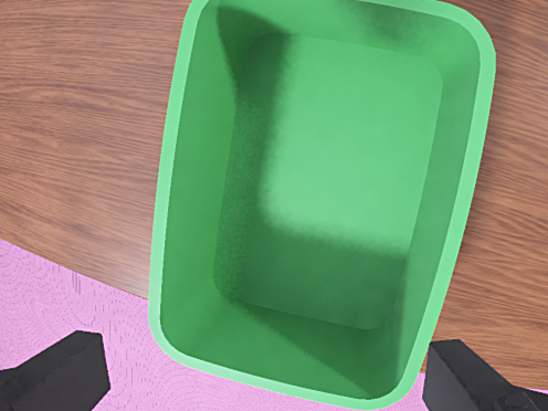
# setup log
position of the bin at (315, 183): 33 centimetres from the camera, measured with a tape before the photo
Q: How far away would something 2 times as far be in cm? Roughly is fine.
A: 66 centimetres
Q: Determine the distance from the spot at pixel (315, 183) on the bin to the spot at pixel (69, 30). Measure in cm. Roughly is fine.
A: 32 centimetres
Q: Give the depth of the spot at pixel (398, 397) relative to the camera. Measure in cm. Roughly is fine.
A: 23 centimetres
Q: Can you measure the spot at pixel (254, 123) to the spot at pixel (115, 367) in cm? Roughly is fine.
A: 192 centimetres
